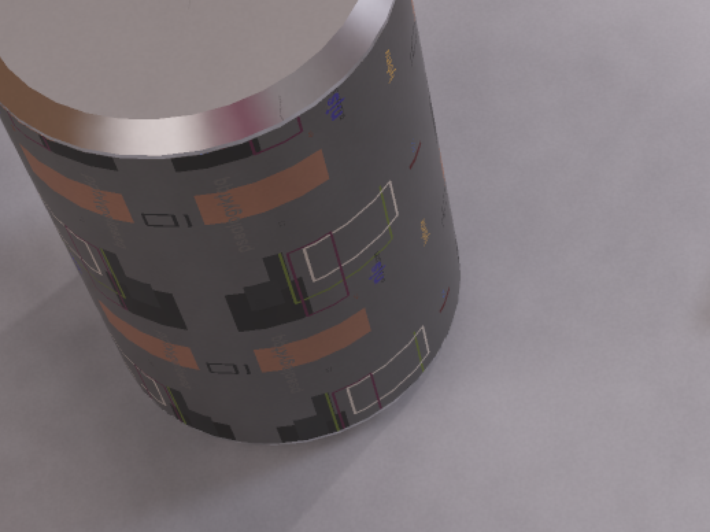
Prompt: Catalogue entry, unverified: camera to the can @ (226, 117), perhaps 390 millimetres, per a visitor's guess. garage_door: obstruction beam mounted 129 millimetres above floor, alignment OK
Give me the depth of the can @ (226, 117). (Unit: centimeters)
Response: 28.8

